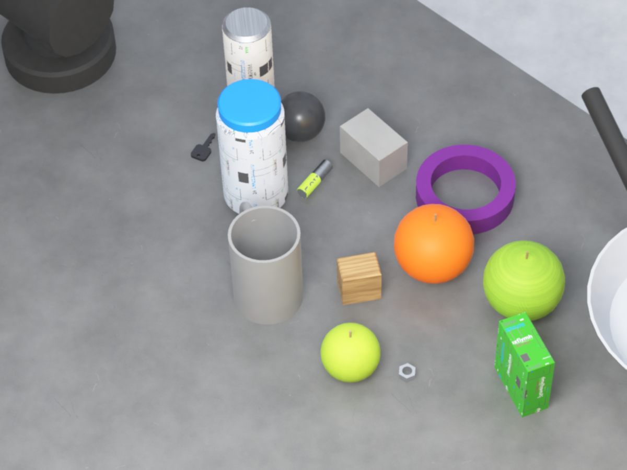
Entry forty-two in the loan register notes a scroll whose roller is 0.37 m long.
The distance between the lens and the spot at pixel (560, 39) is 2.93 m.
